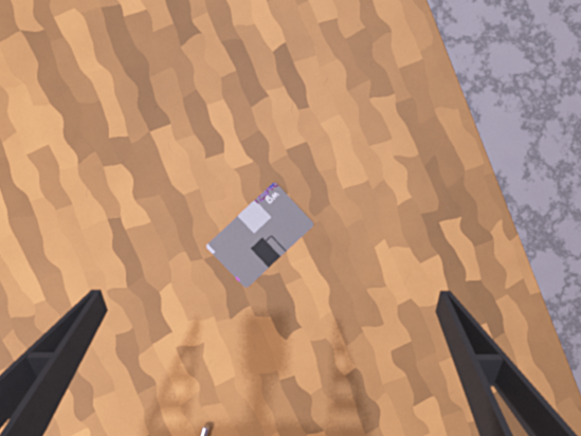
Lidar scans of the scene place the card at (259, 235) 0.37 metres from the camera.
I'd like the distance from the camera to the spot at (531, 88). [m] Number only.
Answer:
1.033
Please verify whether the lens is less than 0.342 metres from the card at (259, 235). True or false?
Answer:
false
